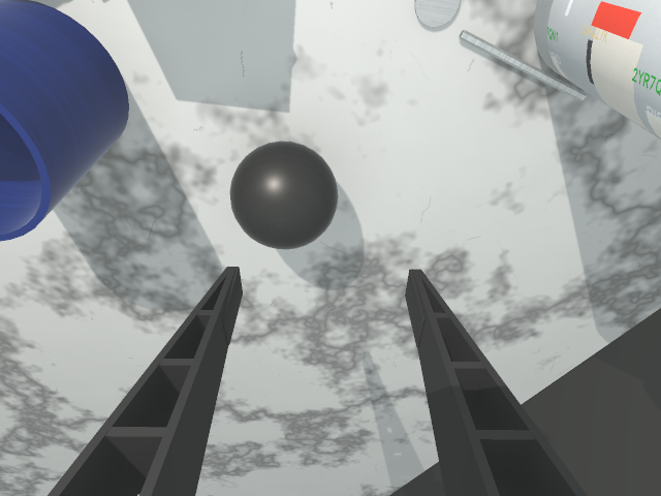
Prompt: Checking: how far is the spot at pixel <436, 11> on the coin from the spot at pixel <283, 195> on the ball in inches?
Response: Roughly 4.3 inches.

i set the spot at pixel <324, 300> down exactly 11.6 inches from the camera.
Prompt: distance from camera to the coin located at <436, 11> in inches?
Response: Roughly 7.1 inches.

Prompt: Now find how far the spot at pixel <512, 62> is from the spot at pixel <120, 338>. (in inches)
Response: Roughly 12.7 inches.

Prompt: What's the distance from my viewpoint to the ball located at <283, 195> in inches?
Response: Roughly 7.1 inches.

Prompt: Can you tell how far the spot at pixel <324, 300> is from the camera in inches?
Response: 11.6 inches.

